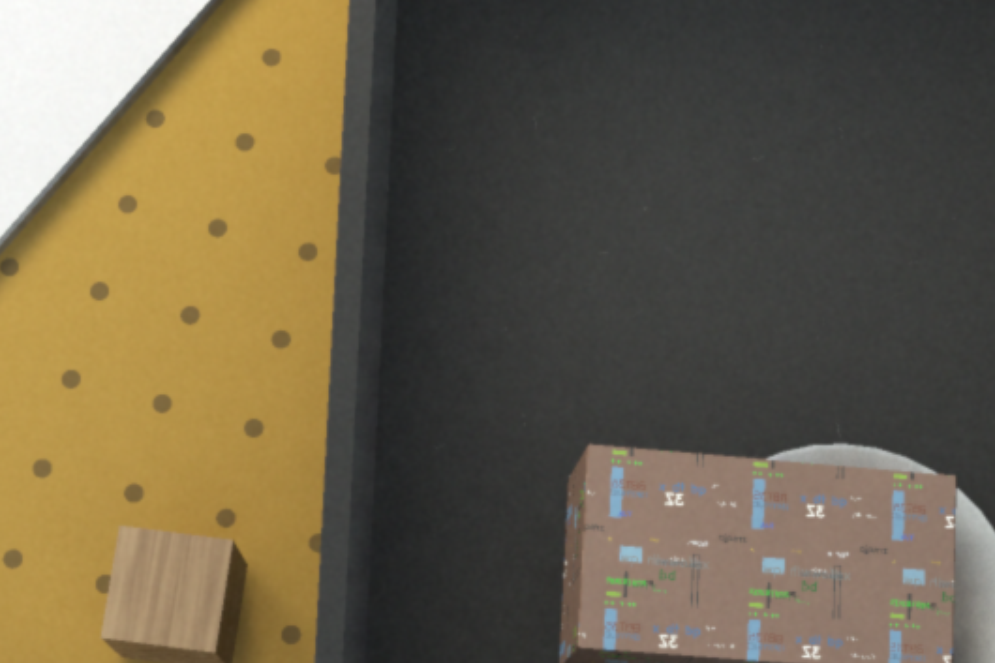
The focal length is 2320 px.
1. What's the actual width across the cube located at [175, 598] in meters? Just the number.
0.06
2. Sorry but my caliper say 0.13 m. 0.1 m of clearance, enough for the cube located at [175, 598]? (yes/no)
no
